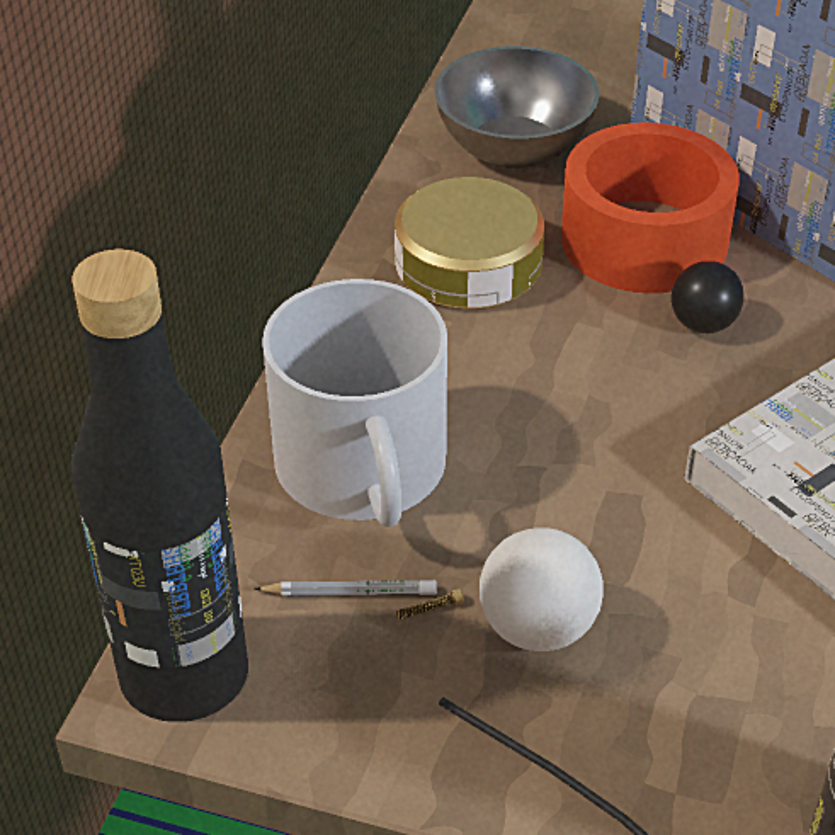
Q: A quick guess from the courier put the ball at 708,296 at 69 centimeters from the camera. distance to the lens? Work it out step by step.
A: Physical size ~ 3.8 cm
Edges: (672, 296), (744, 296)
Size in pixels = 744 - 672 = 72 px
Focal length ~ 1680 px
Distance = focal length * physical size / size in pixels = 1680 * 3.8 / 72 = 88.7 cm
